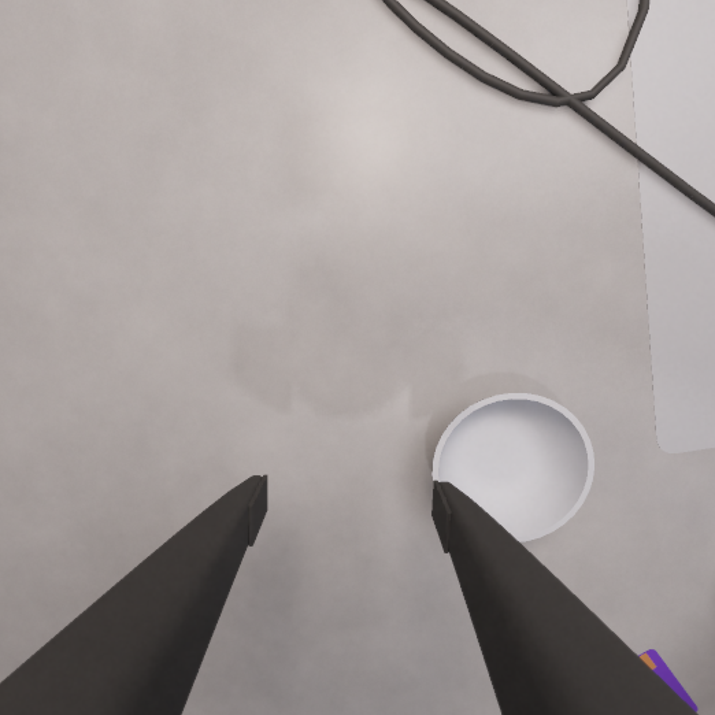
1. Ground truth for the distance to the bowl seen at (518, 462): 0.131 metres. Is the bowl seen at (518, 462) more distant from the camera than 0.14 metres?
No
